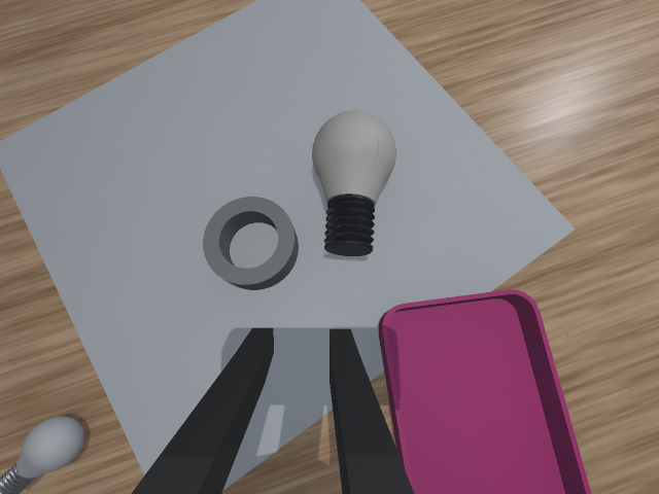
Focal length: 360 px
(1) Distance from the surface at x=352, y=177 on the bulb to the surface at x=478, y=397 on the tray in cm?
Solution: Approx. 12.8 cm.
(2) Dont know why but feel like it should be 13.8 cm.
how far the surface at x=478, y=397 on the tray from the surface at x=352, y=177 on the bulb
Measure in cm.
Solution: Approx. 12.8 cm.
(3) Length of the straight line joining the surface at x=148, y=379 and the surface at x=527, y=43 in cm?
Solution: Approx. 31.6 cm.
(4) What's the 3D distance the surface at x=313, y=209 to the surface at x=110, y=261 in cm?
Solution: Approx. 12.3 cm.
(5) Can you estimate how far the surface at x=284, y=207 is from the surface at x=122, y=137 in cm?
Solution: Approx. 11.9 cm.
